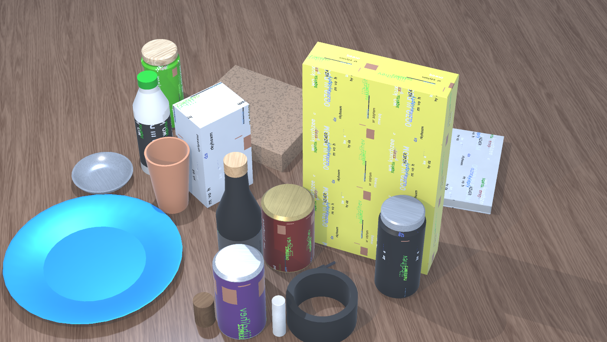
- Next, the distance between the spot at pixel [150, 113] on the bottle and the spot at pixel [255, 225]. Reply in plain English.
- About 0.3 m, straight-line.
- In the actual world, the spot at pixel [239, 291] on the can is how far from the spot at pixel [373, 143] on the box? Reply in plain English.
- The distance is about 0.26 m.
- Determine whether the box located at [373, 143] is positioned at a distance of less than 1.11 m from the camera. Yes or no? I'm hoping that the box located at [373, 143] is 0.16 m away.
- no
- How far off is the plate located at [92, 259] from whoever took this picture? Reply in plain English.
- Its depth is about 1.47 m.
